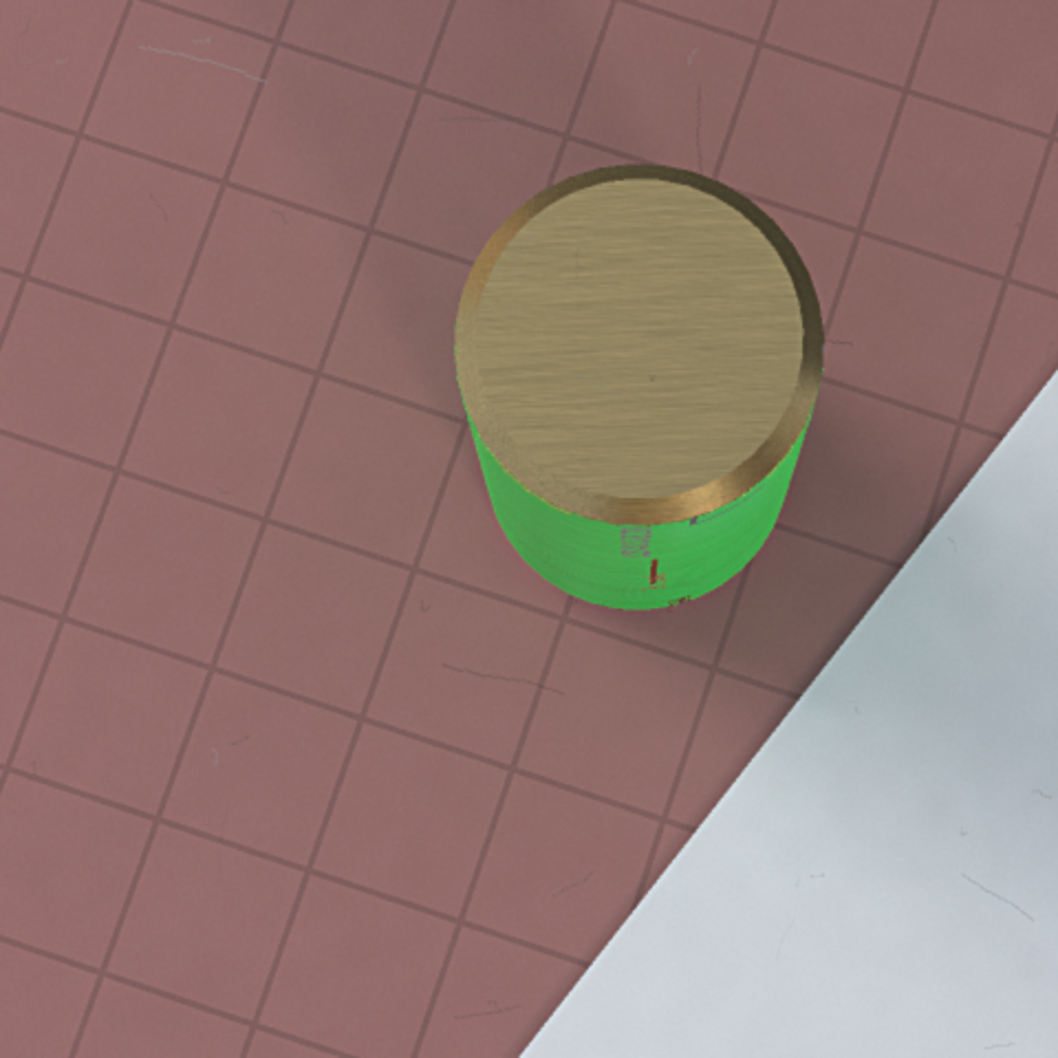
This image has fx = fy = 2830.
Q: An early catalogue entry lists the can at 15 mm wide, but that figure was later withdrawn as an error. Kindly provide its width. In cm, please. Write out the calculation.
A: Distance from the camera ≈ 50.2 cm
Endpoints: (472, 432), (822, 334)
Size in pixels = √((822 - 472)² + (432 - 334)²) = 363 px
Actual size = distance from the camera × size in pixels / focal length = 50.2 × 363 / 2830 = 6.4 cm
